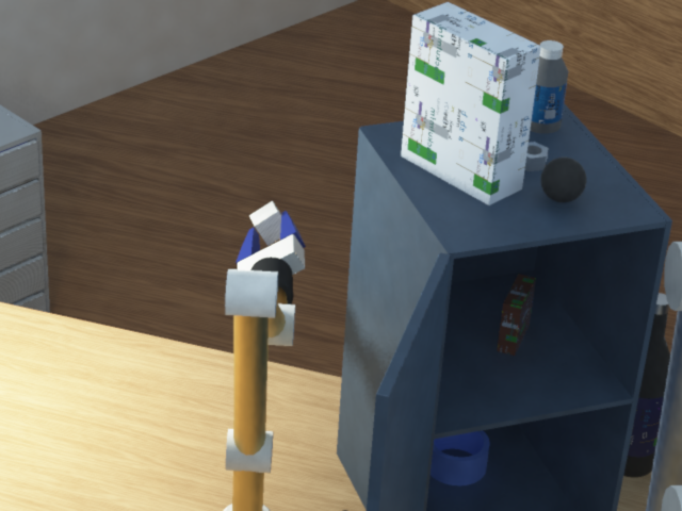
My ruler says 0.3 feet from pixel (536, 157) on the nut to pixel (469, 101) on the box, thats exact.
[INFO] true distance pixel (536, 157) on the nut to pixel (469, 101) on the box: 0.3 feet
